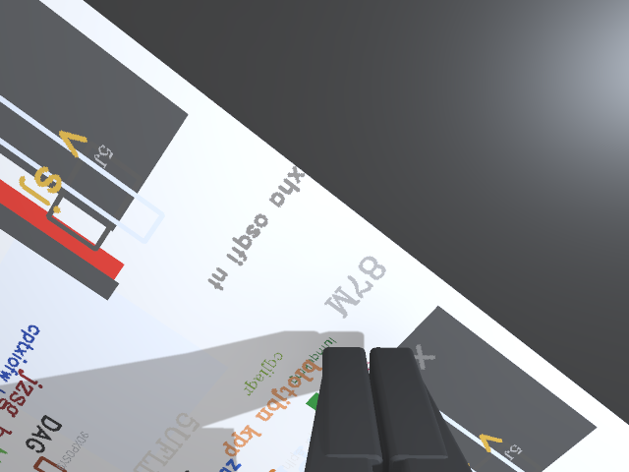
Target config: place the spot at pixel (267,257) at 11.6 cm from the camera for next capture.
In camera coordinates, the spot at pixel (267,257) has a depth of 10.8 cm.
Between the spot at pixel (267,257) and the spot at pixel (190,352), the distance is 3.7 cm.
